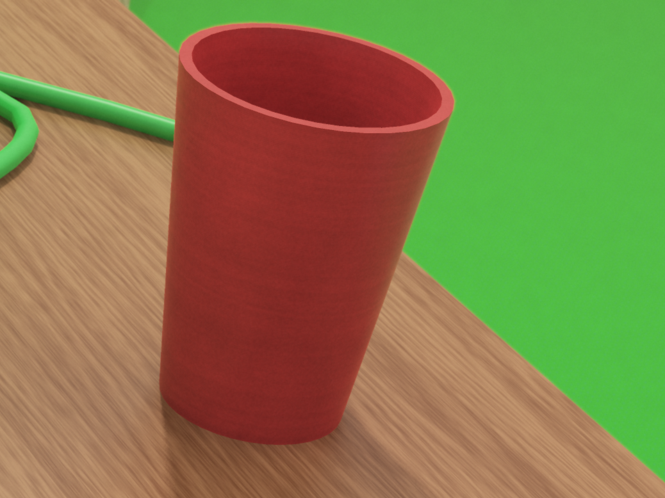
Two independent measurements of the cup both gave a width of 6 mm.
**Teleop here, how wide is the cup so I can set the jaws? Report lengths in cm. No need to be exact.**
6 mm can't be right. It looks like about 6 centimeters.

